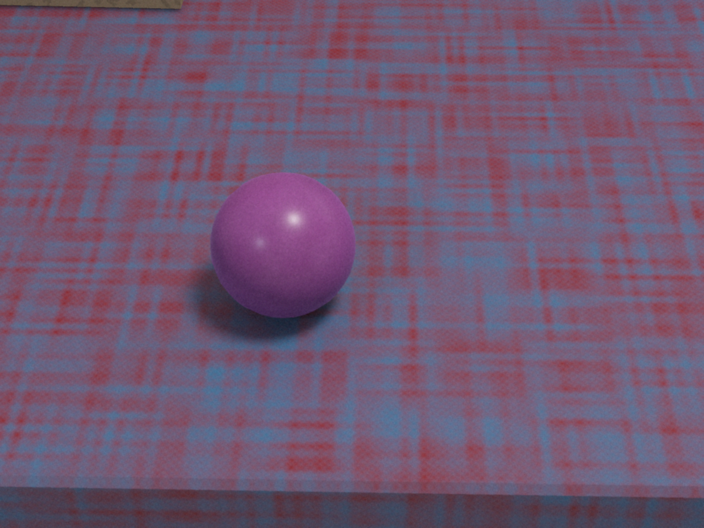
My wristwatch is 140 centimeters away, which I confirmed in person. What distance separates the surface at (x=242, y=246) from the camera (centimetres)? About 34 centimeters
